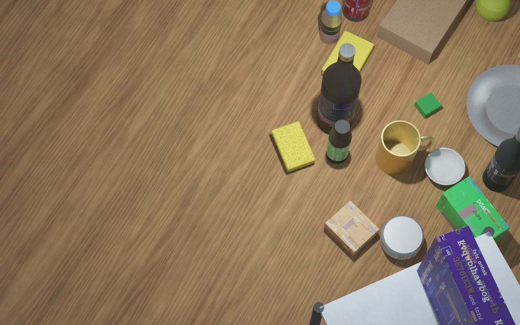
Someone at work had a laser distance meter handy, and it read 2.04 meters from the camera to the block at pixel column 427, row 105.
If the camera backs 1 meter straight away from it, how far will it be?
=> 3.04 meters
